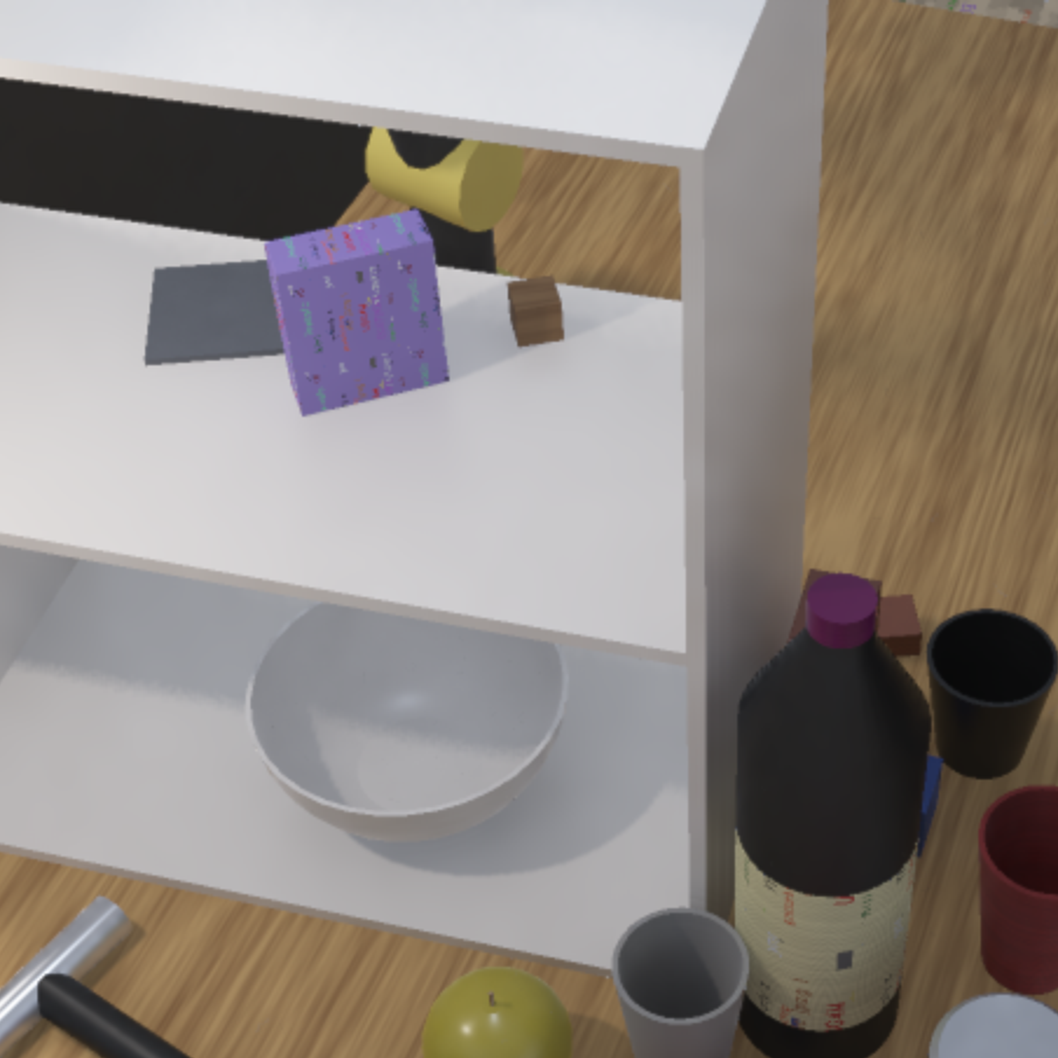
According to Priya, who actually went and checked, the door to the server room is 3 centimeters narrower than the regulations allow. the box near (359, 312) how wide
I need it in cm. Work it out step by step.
Distance ~ 98.5 cm
Edge pixels: (281, 329), (439, 295)
Size in the image = sqrt((439 - 281)**2 + (329 - 295)**2) = 162 px
Focal length ~ 2040 px
True size = distance * size in the image / focal length = 98.5 * 162 / 2040 = 7.8 cm
